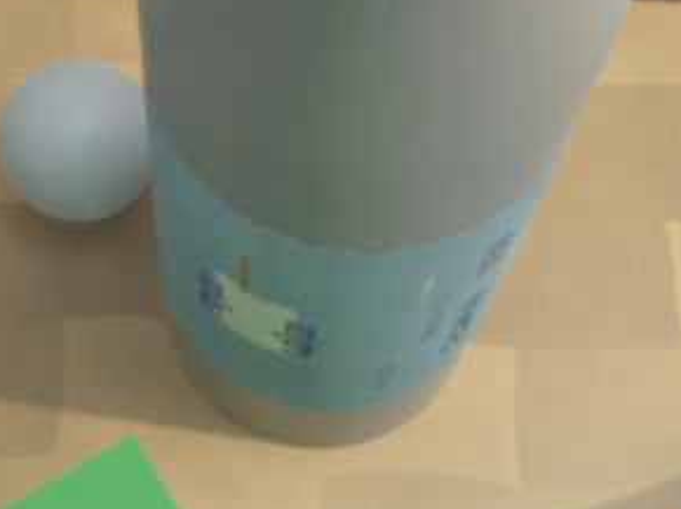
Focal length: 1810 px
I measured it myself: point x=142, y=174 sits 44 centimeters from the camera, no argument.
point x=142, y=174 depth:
44 centimeters
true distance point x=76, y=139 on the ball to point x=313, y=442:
9 centimeters
